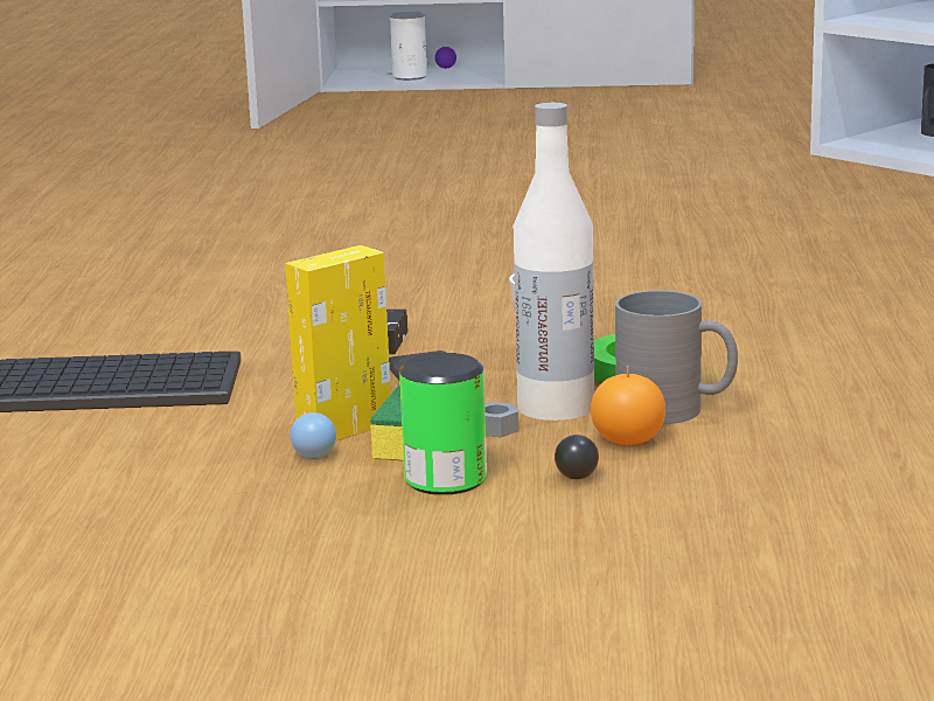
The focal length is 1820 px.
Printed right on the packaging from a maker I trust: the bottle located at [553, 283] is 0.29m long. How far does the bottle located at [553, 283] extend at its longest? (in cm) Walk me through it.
Physical size ≈ 29.0 cm (from the question)
Answer: 29.0 cm
